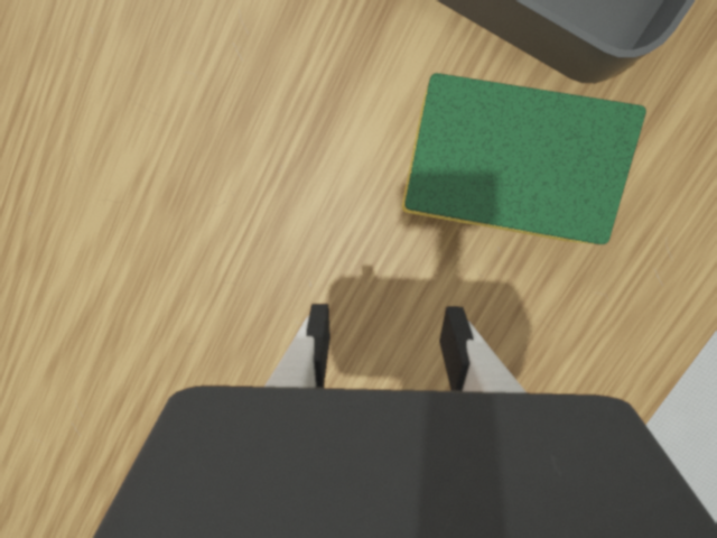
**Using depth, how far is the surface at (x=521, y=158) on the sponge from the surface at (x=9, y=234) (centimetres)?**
35.6

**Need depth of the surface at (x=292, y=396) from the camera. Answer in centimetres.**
7.9

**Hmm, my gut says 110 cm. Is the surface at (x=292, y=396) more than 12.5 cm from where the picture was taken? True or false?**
false

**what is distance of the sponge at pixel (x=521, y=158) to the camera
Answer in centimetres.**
18.2

